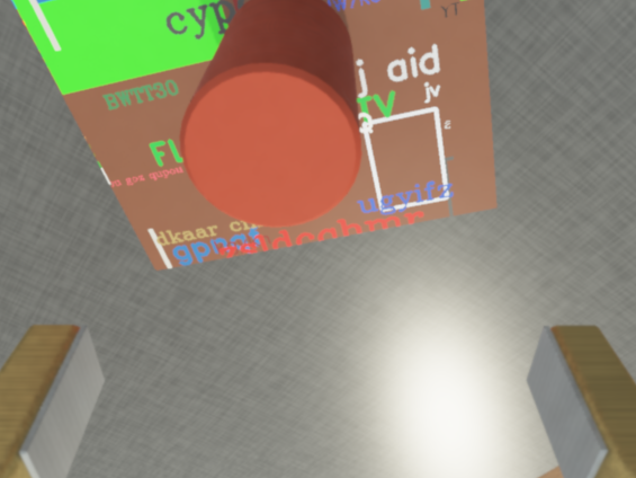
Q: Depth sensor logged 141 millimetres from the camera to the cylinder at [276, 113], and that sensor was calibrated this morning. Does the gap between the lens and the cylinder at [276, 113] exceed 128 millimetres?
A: yes
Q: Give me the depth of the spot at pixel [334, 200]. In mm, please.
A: The depth is 156 millimetres.
